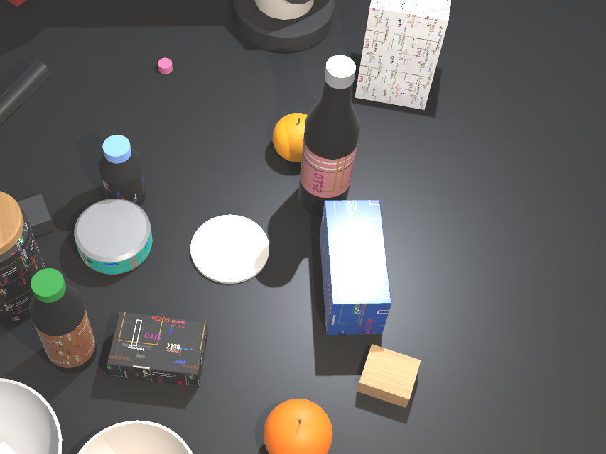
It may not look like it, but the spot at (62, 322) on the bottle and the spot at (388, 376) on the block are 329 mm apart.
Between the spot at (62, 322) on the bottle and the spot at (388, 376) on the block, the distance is 329 mm.
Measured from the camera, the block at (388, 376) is 931 mm away.
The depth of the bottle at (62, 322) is 846 mm.
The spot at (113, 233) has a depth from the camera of 989 mm.
